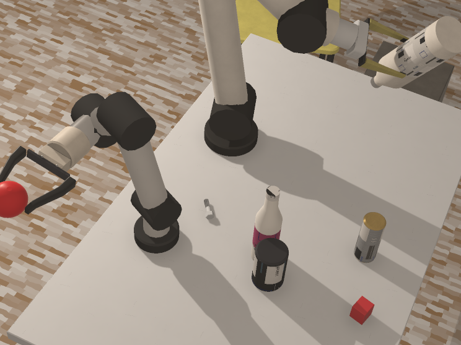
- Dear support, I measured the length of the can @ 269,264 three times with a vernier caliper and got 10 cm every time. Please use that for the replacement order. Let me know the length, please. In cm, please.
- 10 cm
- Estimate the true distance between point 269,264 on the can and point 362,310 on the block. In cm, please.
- 18 cm
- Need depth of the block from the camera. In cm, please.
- 135 cm
